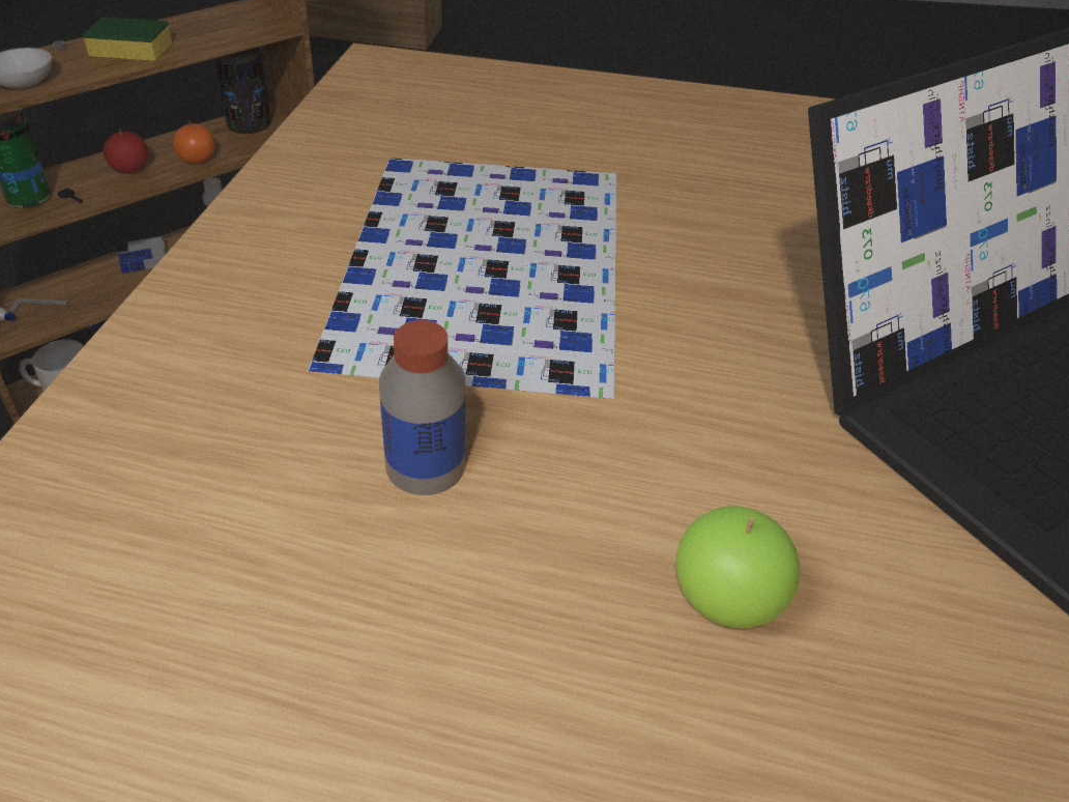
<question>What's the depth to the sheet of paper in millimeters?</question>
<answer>725</answer>
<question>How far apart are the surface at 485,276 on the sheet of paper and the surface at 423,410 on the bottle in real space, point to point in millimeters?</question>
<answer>235</answer>
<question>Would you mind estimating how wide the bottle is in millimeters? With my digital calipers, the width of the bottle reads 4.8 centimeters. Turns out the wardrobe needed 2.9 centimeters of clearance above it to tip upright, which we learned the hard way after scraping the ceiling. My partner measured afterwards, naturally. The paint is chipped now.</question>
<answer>48</answer>
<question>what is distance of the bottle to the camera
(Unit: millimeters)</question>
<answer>512</answer>
